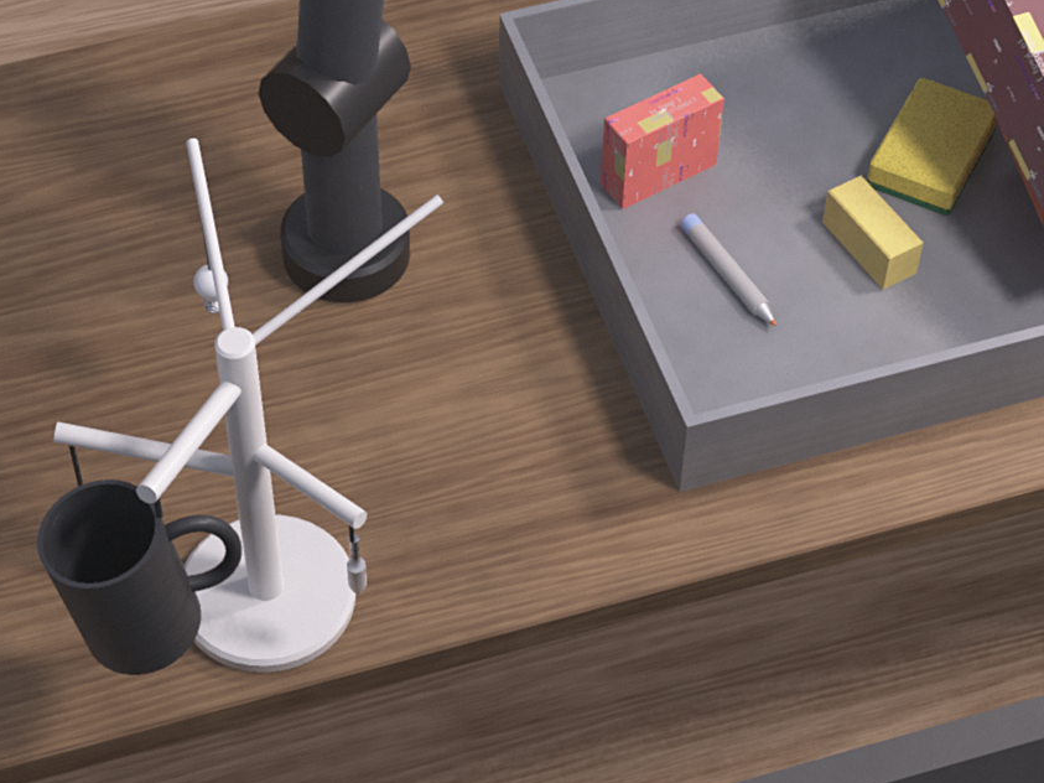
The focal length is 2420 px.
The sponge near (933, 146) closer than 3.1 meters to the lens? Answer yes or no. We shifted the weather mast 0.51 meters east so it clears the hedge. yes
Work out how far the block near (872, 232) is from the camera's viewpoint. 1.7 meters
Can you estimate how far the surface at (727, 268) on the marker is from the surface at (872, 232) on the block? 0.1 meters
